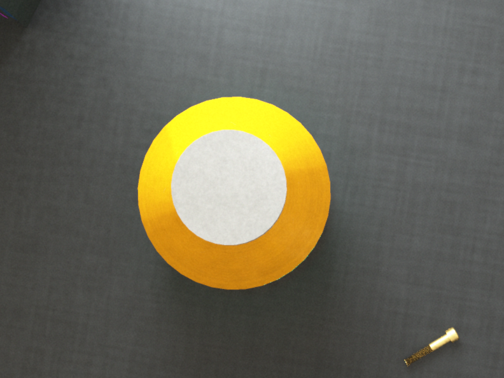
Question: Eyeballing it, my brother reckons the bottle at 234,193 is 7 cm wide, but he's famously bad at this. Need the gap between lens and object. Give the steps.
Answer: Real span ~ 5.4 cm
Edges: (143, 163), (324, 223)
Apparent span = sqrt((324 - 143)**2 + (223 - 163)**2) = 191 px
Focal length ~ 2020 px
Depth = focal length * real span / apparent span = 2020 * 5.4 / 191 = 57.1 cm
